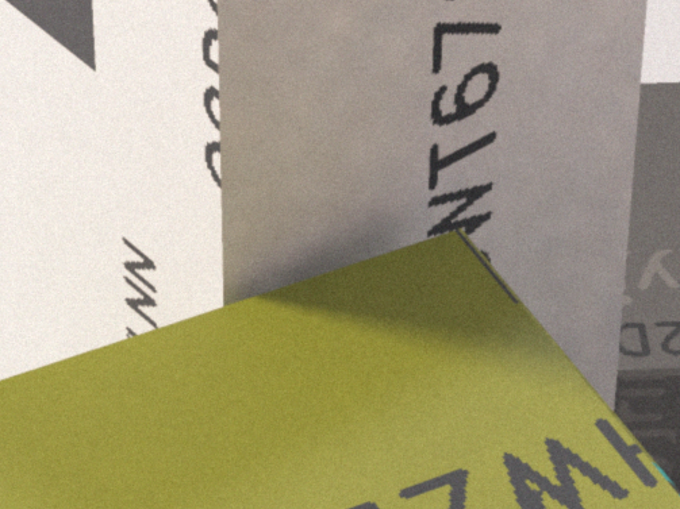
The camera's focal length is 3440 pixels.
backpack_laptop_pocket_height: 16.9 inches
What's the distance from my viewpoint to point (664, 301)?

The depth is 21.2 inches.

